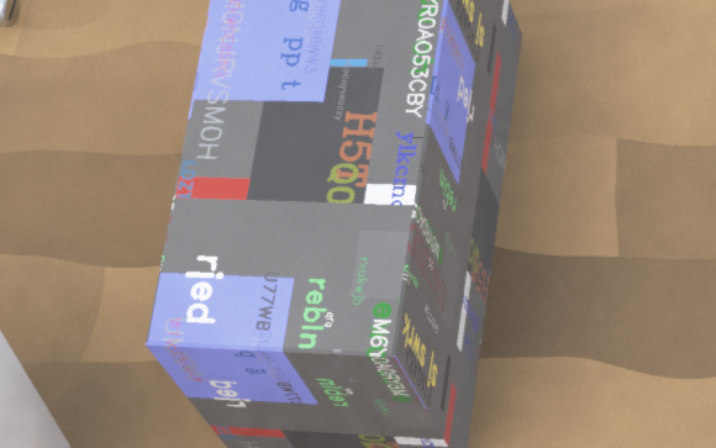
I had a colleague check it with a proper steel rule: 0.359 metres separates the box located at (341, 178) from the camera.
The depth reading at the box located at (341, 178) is 0.359 metres.
